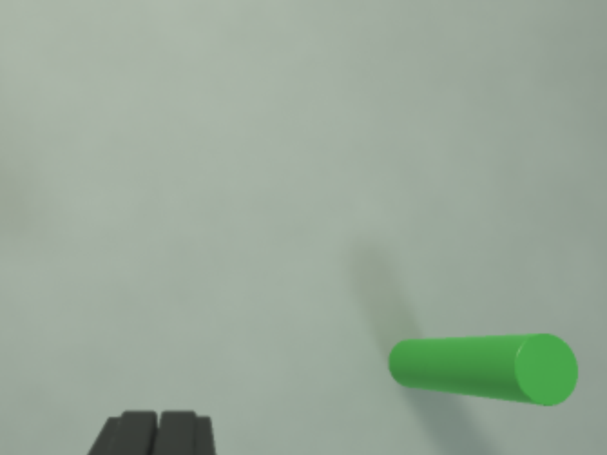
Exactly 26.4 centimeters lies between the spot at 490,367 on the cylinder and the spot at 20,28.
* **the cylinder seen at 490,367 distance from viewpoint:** 18.8 centimeters
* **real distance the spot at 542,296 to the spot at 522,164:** 7.7 centimeters
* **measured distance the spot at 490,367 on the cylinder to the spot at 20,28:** 26.4 centimeters
